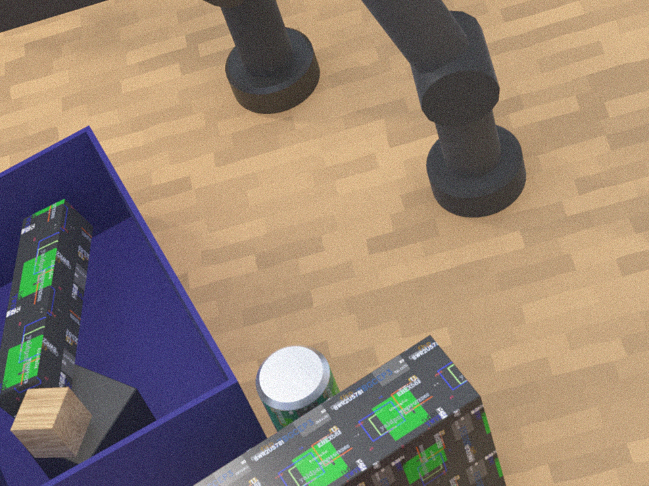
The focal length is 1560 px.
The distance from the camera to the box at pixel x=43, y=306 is 119 cm.
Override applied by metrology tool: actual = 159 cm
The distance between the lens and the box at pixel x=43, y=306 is 159 cm.
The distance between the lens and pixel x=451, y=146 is 166 cm.
